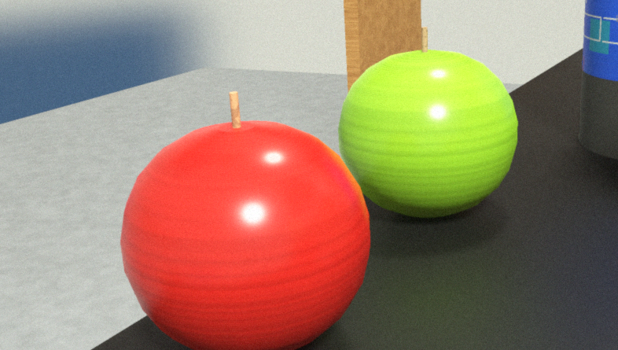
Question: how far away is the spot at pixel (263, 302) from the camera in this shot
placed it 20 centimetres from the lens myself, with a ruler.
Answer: The z-distance from the camera to the spot at pixel (263, 302) is 20 centimetres.

